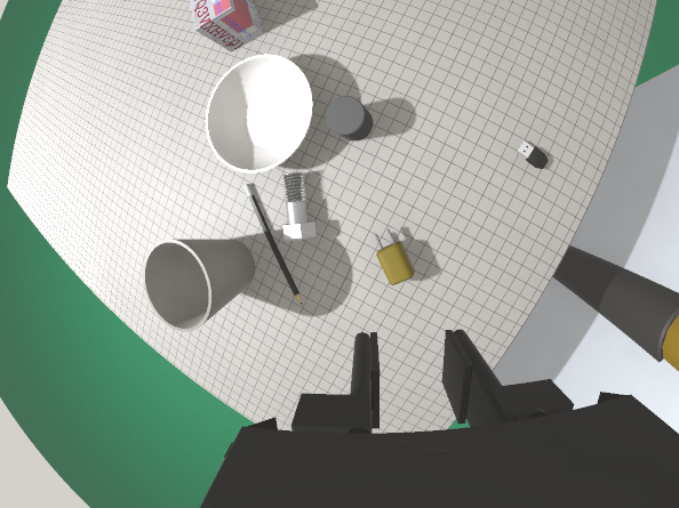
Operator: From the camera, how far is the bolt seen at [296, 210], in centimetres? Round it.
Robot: 33
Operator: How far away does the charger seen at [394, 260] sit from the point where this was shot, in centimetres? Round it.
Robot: 31
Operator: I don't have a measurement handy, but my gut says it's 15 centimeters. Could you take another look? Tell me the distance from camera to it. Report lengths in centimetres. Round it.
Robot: 31
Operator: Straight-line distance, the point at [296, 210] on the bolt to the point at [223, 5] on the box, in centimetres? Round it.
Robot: 22
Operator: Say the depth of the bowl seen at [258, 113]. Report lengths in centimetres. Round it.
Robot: 35
